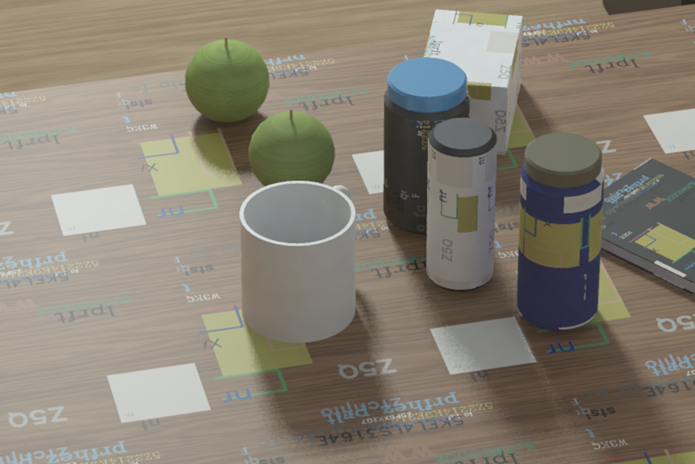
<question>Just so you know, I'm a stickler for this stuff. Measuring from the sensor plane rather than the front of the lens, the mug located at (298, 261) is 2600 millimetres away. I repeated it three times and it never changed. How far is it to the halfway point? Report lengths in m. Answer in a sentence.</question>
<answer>It works out to 1.3 metres.</answer>
